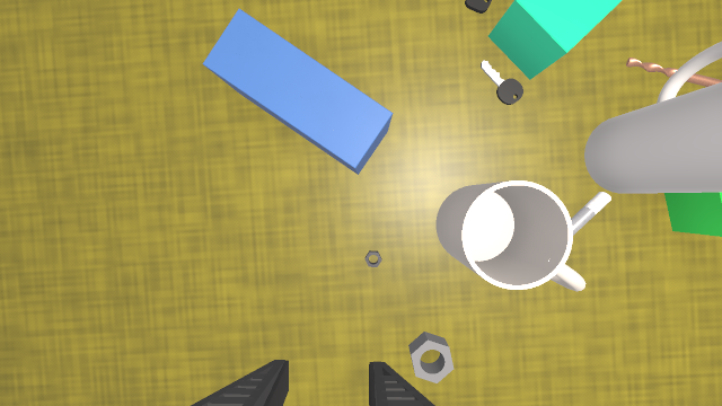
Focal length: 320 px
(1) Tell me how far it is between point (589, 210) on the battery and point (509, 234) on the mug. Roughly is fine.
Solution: ~7 centimeters.
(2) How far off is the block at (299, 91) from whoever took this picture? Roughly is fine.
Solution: ~21 centimeters.
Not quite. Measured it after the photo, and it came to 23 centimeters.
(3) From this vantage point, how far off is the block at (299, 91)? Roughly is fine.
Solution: 23 centimeters.
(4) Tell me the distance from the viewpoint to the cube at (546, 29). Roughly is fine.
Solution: ~24 centimeters.
